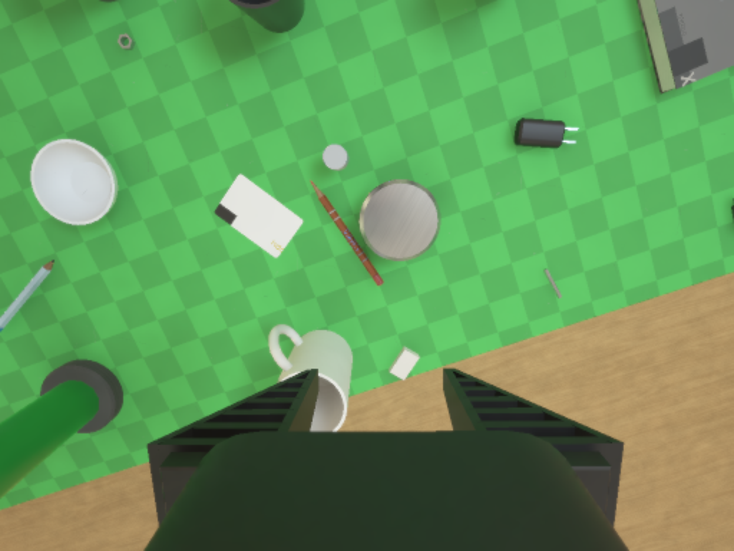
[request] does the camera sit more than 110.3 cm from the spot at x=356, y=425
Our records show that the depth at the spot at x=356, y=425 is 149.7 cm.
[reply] Yes.
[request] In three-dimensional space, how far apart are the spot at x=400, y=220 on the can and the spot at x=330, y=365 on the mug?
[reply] Approx. 15.7 cm.
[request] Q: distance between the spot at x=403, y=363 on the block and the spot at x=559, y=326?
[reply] Approx. 18.2 cm.
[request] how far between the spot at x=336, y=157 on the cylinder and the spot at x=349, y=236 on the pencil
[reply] Approx. 8.5 cm.
